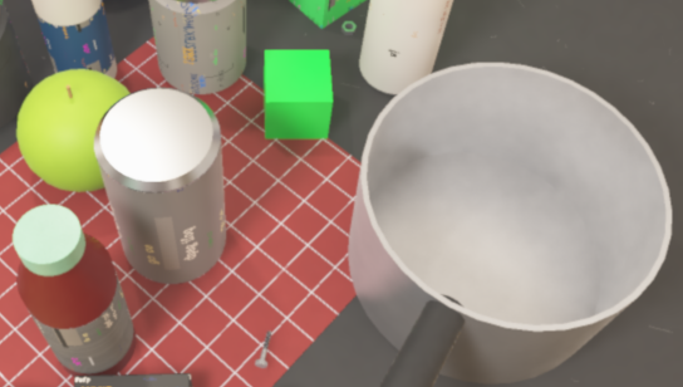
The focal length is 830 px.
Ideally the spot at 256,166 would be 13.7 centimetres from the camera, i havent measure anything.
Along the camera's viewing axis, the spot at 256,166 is 56.4 centimetres out.
